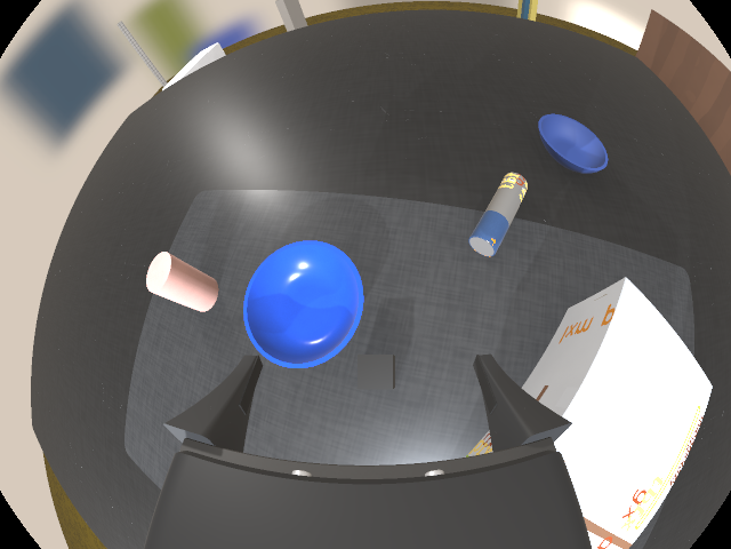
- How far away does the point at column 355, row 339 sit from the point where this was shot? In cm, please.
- roughly 17.1cm
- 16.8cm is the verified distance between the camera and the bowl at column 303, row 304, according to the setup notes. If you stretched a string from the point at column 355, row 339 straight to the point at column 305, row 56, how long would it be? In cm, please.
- roughly 44.7cm
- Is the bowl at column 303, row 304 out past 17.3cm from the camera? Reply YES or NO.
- NO
